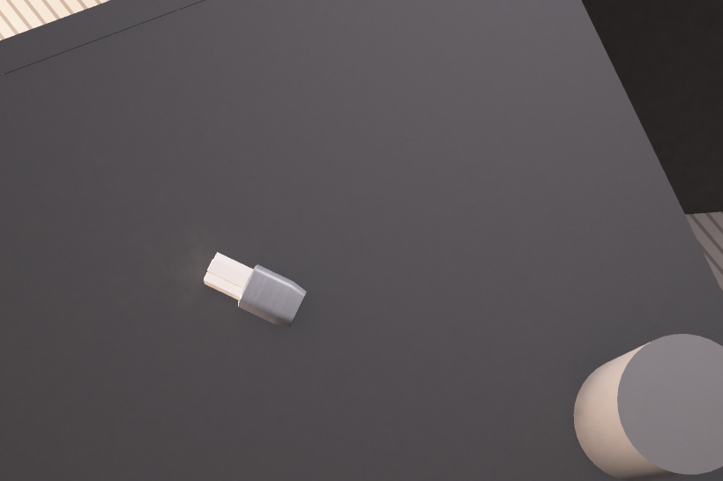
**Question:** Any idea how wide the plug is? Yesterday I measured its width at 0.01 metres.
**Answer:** 0.01 metres.

